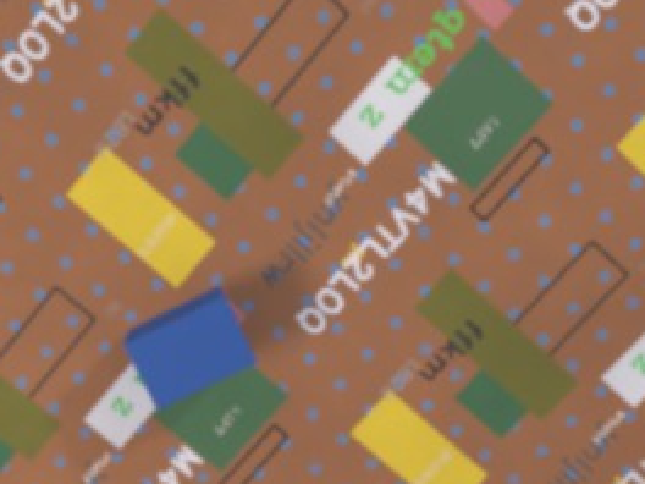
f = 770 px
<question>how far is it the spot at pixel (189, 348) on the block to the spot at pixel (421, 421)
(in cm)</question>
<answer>approx 12 cm</answer>
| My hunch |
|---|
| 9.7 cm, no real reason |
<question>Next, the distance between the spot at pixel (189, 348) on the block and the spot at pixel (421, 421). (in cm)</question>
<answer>Around 12 cm, point to point.</answer>
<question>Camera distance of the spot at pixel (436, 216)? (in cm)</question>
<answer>It's about 35.4 cm away.</answer>
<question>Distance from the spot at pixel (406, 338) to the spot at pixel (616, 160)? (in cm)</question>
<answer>About 11.5 cm, straight-line.</answer>
